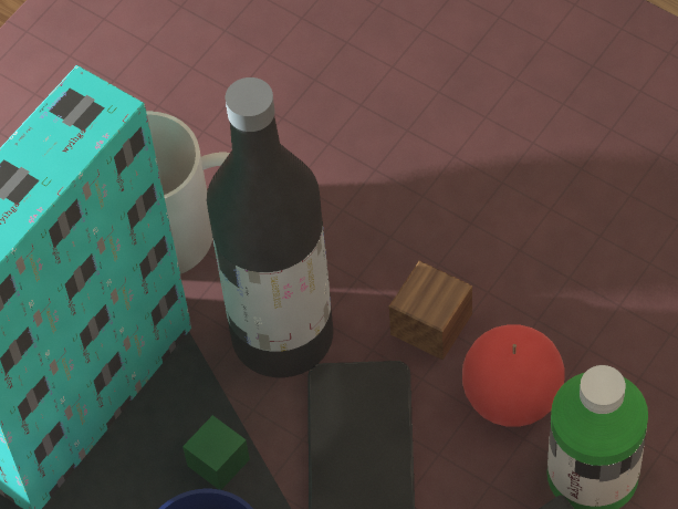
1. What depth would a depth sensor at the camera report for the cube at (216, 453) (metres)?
1.6 m
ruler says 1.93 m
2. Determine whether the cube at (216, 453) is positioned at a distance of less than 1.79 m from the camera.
no
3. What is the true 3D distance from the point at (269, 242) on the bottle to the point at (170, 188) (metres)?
0.31 m
